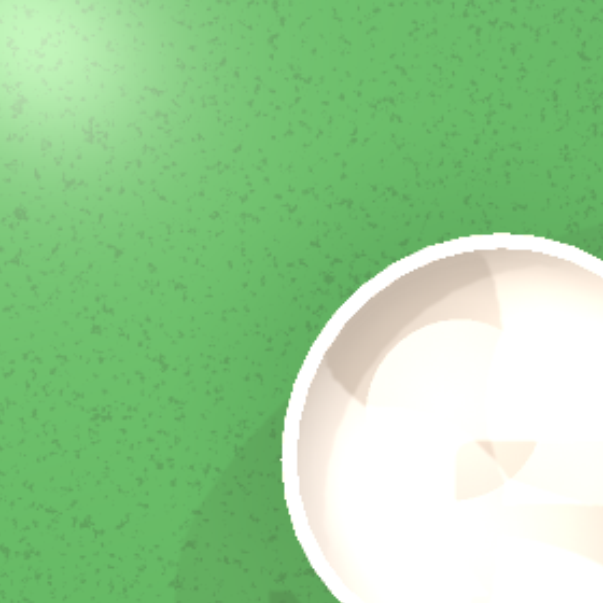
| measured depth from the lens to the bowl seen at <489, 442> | 18cm |
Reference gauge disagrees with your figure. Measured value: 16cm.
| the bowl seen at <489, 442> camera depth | 16cm |
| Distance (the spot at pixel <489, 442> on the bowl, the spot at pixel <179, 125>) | 10cm |
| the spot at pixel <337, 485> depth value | 15cm |
